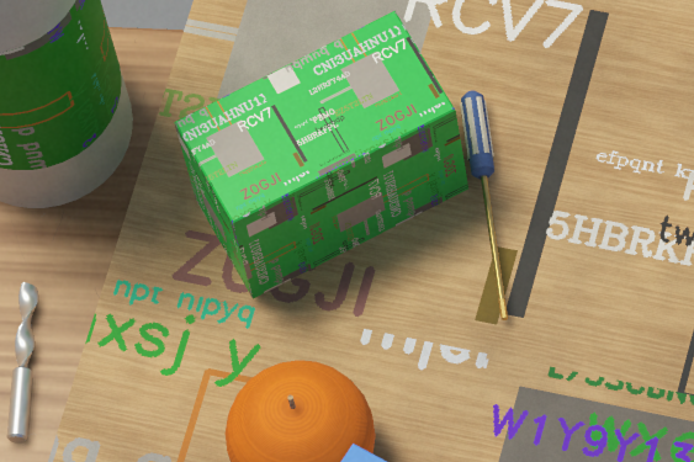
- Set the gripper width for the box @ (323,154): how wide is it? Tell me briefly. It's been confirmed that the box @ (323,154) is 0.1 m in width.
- Width-wise, the box @ (323,154) comes in at 0.1 m.
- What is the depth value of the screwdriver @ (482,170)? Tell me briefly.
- The distance from the camera to the screwdriver @ (482,170) is 1.79 m.
